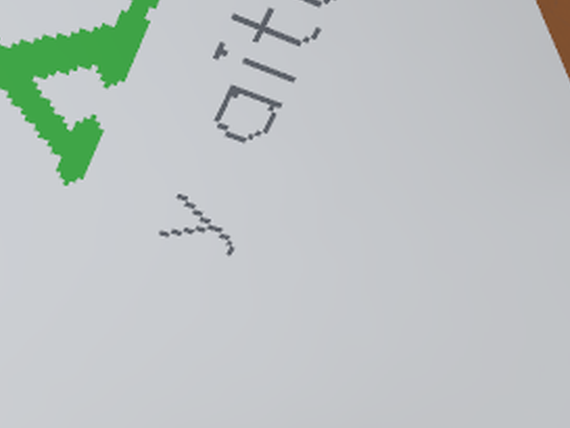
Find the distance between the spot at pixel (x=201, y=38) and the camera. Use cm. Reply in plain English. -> Looks like 7.9 cm.
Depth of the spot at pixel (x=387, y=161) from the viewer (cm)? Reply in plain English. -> Approximately 9 cm.
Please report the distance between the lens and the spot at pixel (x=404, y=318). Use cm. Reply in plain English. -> It's 10.1 cm away.
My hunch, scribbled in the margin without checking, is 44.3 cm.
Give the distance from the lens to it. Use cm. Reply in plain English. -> I'd estimate 10.1 cm.
